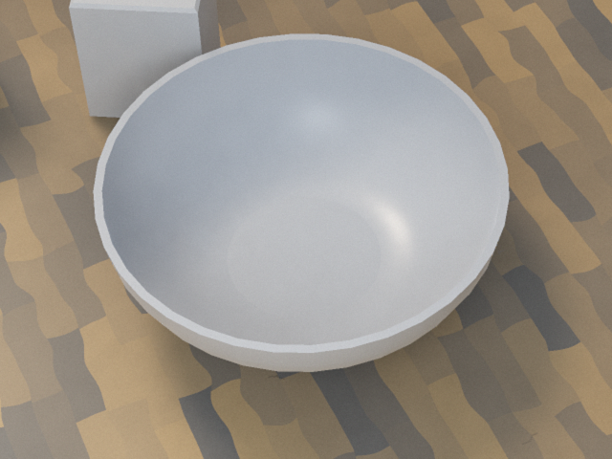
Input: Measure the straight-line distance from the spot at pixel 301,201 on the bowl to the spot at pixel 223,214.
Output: about 3 centimeters
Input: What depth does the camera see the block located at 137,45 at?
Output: about 59.7 centimeters
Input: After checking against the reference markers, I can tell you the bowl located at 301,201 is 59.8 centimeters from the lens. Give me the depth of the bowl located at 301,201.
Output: 59.8 centimeters
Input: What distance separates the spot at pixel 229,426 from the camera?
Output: about 54.2 centimeters
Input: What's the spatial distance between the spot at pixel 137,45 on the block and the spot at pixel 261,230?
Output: about 8.5 centimeters
